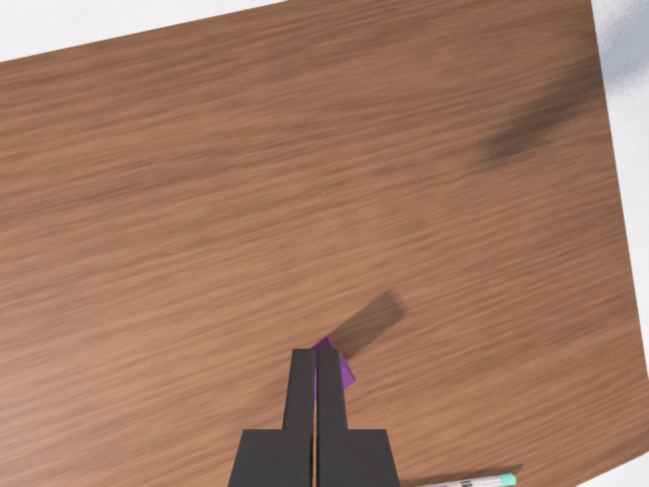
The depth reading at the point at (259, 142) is 0.224 m.
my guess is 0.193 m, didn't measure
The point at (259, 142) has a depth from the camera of 0.224 m.
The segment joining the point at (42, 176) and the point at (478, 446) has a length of 0.373 m.
